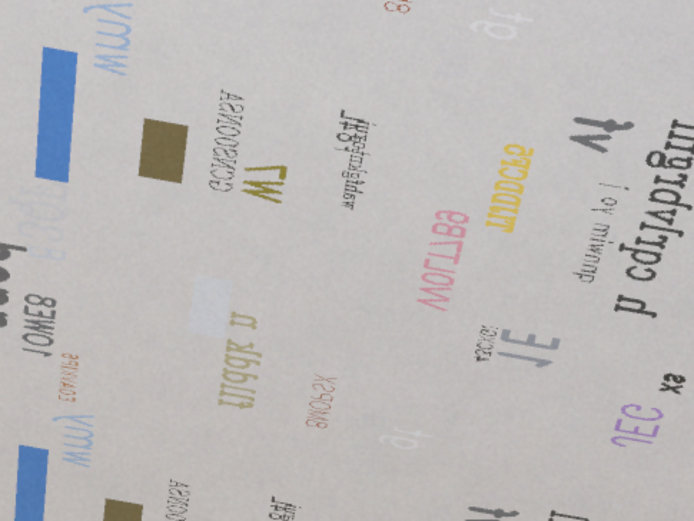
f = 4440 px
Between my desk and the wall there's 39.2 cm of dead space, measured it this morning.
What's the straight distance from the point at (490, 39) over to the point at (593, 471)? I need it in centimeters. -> 9.5 cm
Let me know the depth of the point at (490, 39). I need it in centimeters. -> 45.2 cm
